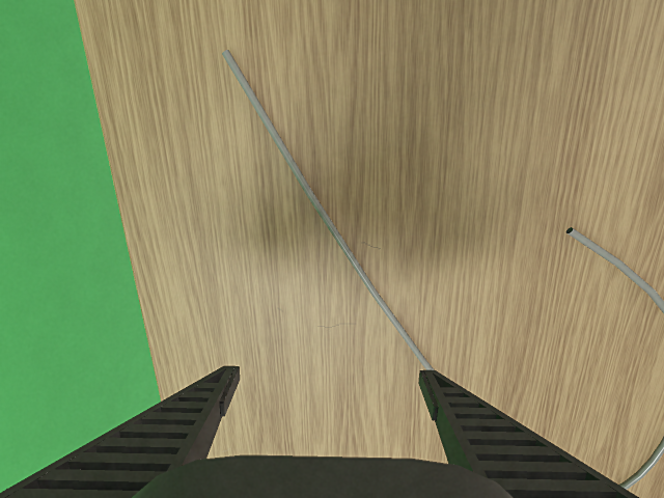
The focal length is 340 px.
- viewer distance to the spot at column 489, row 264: 17 cm
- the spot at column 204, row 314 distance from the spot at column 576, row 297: 19 cm
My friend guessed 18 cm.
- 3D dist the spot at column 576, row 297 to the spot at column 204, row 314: 19 cm
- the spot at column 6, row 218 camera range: 43 cm
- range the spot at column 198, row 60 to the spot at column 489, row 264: 16 cm
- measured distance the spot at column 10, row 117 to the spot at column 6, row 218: 13 cm
